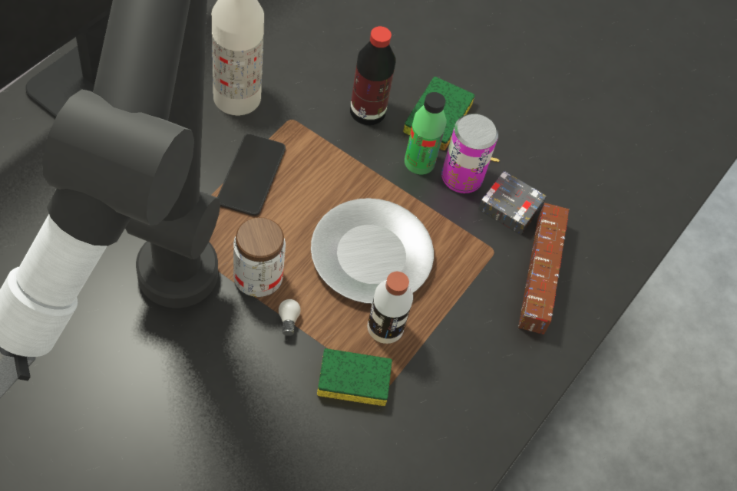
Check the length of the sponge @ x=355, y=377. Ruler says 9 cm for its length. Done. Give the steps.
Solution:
Actual size ≈ 9.0 cm (given)
No estimate is needed, so the answer is 9.0 cm.
